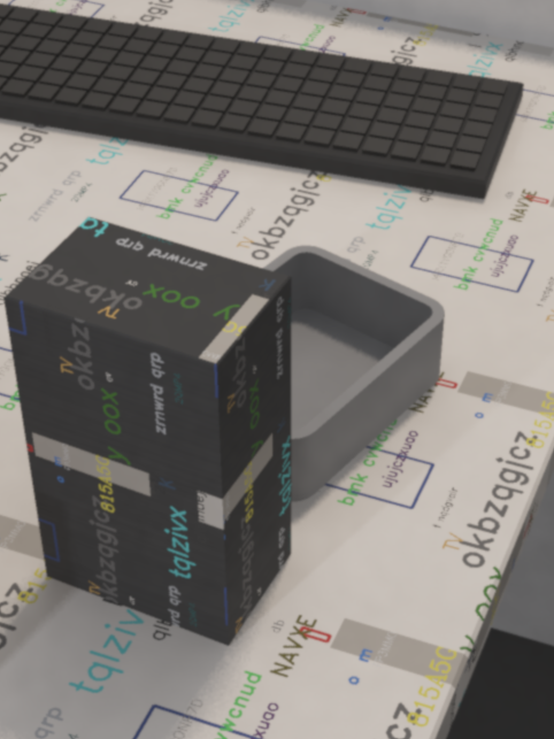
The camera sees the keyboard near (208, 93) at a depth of 41.5 inches.
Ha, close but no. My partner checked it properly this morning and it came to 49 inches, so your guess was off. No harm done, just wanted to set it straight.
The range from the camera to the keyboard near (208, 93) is 49 inches.
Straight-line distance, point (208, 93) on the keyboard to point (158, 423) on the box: 21.7 inches.
